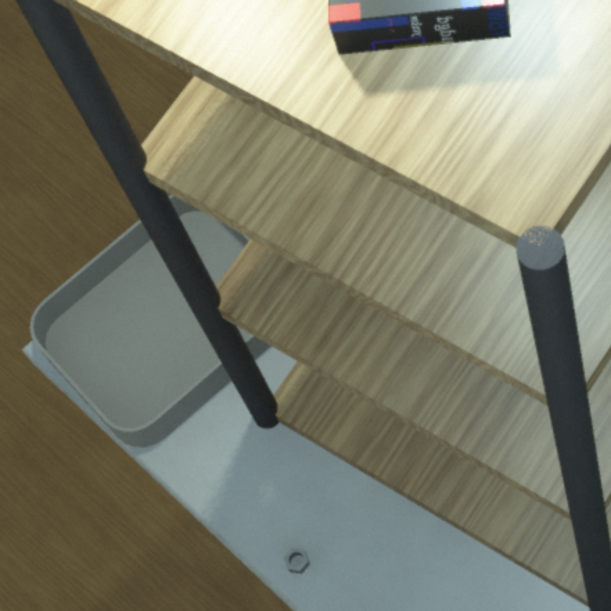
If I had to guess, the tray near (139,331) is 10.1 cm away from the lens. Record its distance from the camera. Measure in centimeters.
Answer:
159
